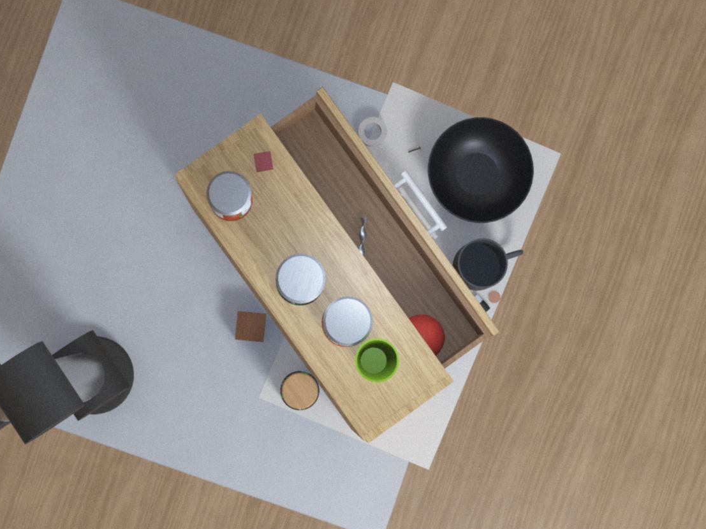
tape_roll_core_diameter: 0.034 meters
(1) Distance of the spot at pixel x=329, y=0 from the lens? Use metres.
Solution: 4.54 meters
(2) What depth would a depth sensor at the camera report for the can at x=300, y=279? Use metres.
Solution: 2.91 meters
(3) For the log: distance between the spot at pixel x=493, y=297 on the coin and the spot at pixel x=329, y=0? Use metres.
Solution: 1.2 meters
